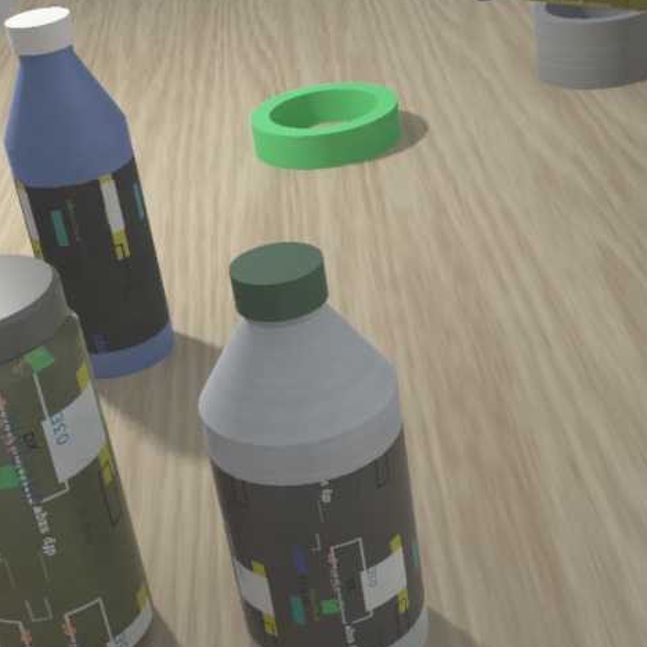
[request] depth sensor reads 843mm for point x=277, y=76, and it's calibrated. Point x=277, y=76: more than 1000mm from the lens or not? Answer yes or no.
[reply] no
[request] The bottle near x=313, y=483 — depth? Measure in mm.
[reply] The camera is 325mm from the bottle near x=313, y=483.
